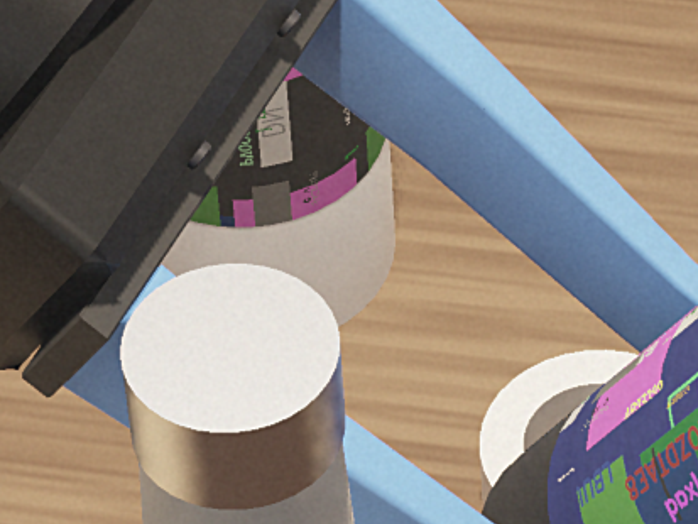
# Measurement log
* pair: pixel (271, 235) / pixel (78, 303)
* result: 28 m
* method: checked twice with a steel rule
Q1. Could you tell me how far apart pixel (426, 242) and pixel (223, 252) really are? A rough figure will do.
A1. 6 centimeters

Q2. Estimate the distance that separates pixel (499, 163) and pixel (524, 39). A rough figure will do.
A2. 30 centimeters

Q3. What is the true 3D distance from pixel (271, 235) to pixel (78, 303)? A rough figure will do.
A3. It looks closer to 28 centimeters, so I'd double-check that 28 m.

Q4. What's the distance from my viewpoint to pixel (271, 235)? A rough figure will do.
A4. 104 centimeters

